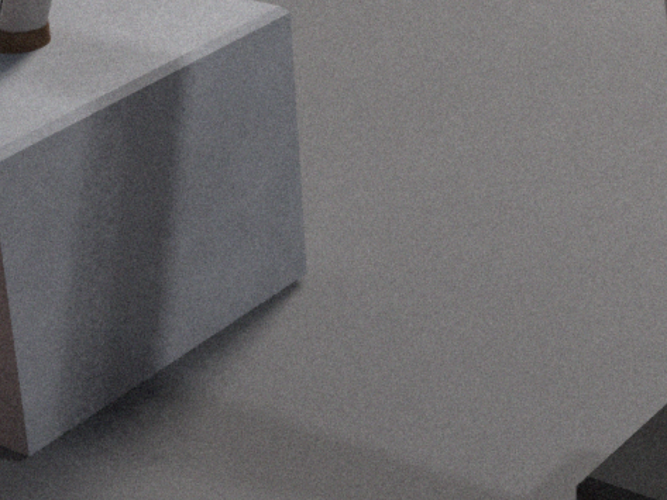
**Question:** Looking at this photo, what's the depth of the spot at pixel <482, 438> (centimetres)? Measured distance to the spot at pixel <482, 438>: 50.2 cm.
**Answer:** 50.2

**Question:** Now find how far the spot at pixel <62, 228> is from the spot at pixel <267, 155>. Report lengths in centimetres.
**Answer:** 7.7

